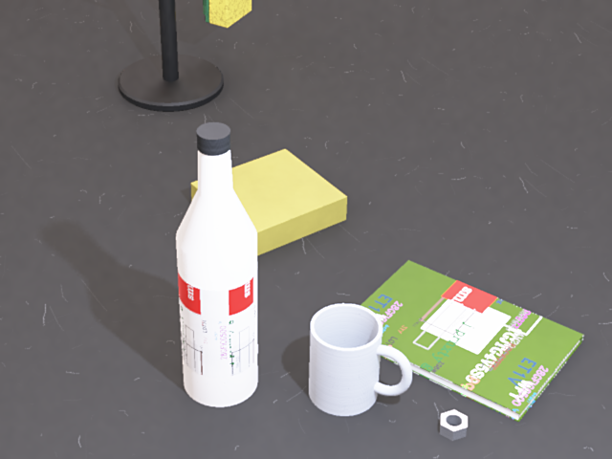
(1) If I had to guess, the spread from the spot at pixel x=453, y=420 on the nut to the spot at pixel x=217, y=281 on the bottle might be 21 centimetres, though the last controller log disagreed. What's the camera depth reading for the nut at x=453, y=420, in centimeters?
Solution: 118.7
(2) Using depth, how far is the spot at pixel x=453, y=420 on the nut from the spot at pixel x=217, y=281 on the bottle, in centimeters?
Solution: 28
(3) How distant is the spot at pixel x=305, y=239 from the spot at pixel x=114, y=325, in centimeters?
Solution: 26.5
